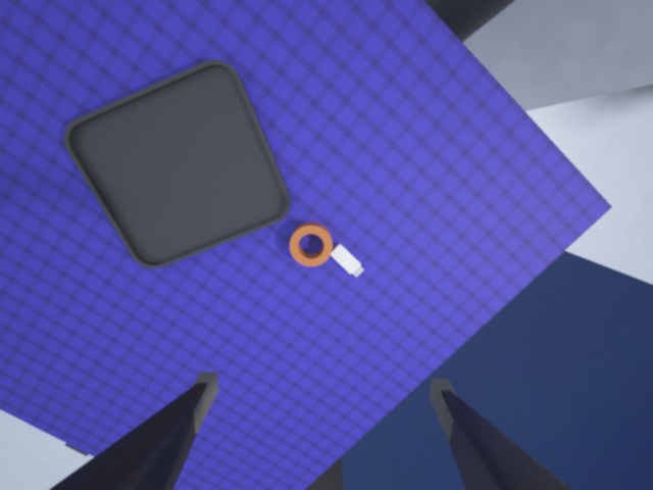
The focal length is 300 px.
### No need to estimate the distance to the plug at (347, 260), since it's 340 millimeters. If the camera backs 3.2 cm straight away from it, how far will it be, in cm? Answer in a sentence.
That would be 37.2 cm.

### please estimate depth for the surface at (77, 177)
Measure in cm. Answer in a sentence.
The depth of the surface at (77, 177) is 31.4 cm.

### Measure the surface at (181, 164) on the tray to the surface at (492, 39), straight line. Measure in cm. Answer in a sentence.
The Euclidean distance from the surface at (181, 164) on the tray to the surface at (492, 39) measures 61.5 cm.

